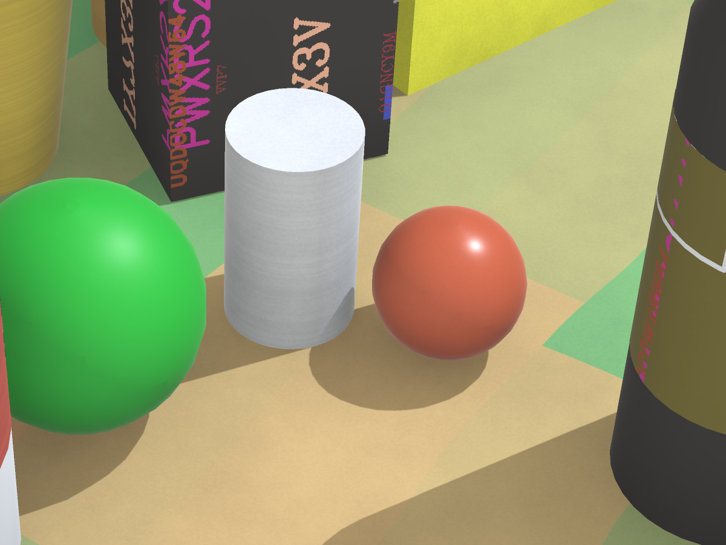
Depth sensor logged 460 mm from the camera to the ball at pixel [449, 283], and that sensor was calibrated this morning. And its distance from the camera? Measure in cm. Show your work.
Distance ≈ 46.0 cm, as given
Answer: 46.0 cm
